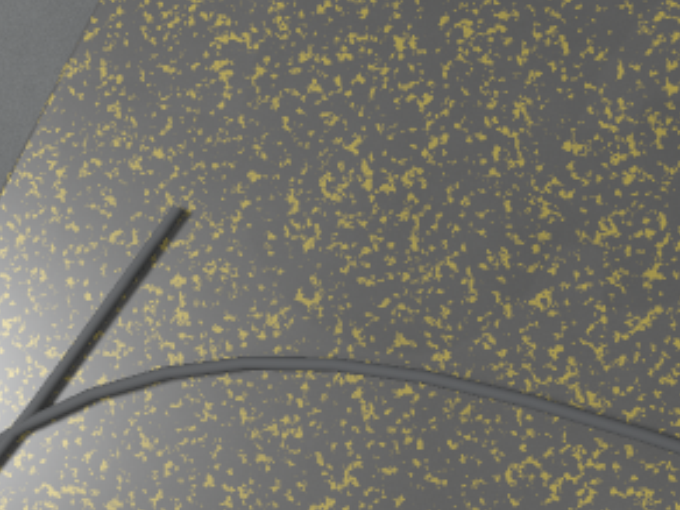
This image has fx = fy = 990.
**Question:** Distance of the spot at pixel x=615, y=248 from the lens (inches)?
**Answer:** I'd estimate 8.9 inches.

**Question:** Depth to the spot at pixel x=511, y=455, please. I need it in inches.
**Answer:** About 8.6 inches.

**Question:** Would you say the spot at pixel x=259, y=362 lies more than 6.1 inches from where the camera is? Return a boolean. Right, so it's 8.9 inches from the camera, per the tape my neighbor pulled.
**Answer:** True.

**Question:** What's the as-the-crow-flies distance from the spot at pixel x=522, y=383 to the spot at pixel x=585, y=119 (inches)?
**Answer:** It comes to 2.4 inches.

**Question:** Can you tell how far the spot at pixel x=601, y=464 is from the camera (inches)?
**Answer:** That's 8.6 inches.

